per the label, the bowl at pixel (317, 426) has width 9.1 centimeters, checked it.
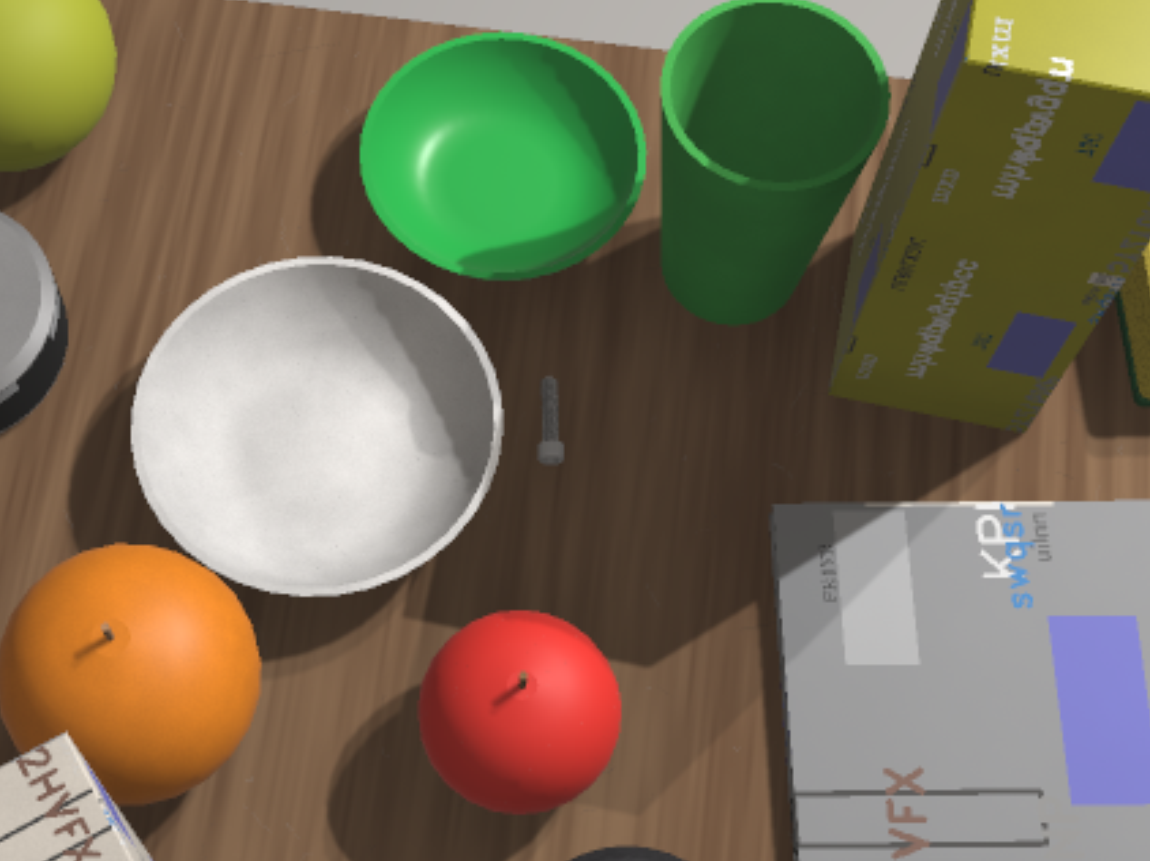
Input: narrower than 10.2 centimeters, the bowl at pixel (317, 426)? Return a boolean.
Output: True
